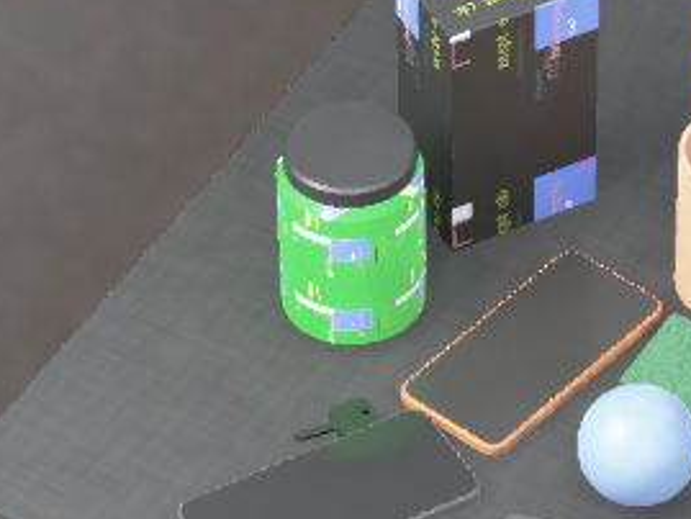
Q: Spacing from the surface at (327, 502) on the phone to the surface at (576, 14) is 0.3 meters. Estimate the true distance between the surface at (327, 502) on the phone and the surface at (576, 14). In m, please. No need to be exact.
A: 0.3 meters
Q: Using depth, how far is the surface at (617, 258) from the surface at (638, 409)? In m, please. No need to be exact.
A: 0.2 meters
